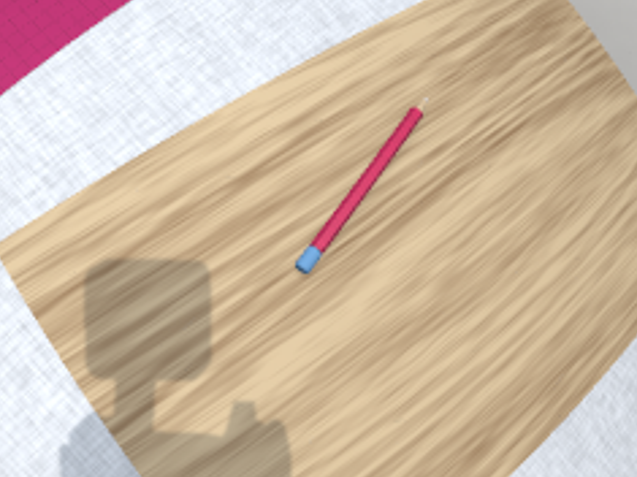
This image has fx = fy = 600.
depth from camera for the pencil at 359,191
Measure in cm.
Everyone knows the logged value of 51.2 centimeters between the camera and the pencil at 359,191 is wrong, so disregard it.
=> 36.1 cm, roughly.
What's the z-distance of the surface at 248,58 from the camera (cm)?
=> It's 37.1 cm away.
